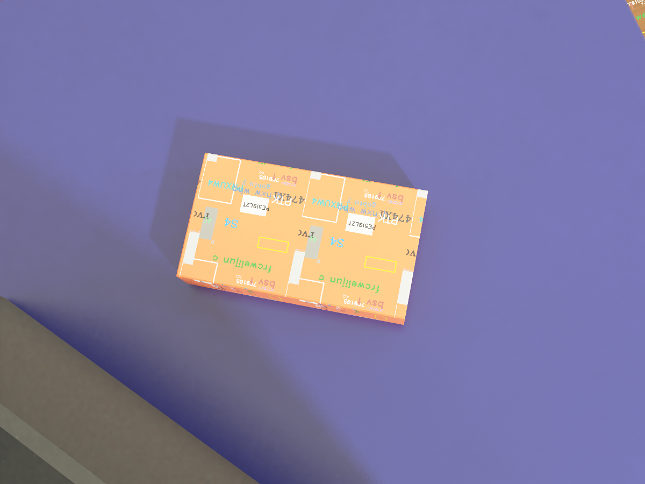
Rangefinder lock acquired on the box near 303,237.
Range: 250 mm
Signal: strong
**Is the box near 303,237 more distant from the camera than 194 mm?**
Yes

